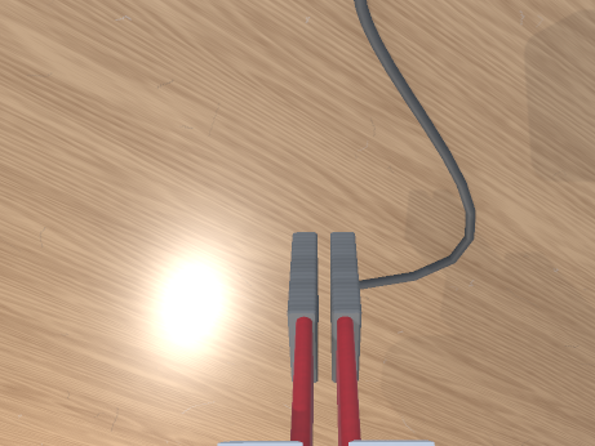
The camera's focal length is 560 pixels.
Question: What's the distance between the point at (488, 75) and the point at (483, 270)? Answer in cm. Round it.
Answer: 11 cm

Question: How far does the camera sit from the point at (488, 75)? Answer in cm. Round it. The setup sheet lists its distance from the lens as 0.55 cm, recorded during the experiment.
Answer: About 23 cm, going by the photo. Is 0.55 cm a typo?

